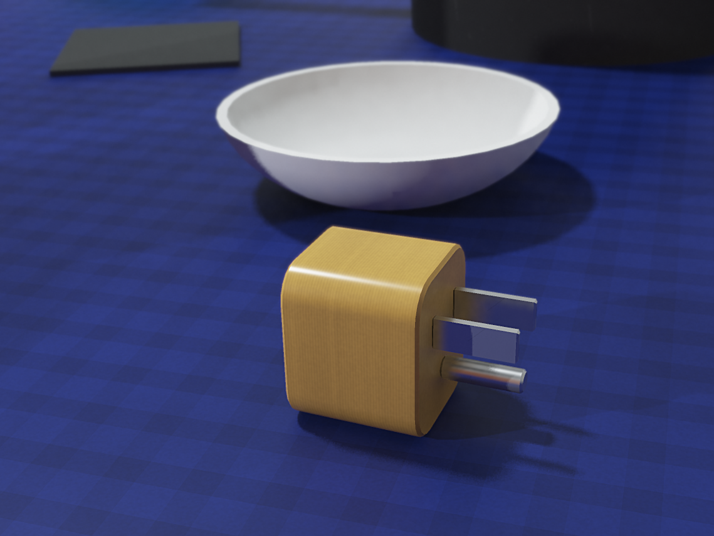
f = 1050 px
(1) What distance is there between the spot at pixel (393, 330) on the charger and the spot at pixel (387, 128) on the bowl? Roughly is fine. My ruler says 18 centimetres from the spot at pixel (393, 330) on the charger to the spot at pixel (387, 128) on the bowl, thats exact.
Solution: 18 centimetres
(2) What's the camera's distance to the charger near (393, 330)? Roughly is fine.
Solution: About 19 centimetres
